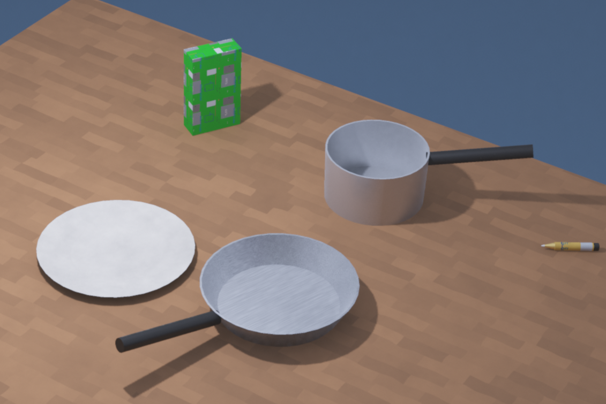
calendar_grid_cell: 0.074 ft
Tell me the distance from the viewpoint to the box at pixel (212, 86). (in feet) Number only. 9.4
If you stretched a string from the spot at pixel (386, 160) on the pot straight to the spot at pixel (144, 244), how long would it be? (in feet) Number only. 1.5
